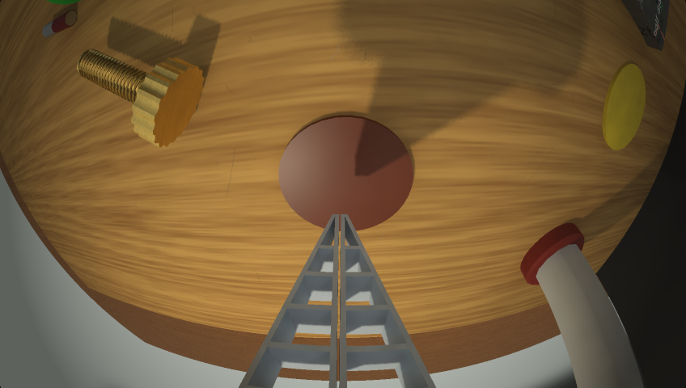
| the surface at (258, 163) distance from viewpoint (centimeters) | 15 |
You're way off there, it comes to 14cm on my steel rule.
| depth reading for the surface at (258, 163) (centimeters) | 14 |
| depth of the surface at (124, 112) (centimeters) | 11 |
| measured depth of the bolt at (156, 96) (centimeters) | 7 |
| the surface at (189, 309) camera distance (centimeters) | 28 |
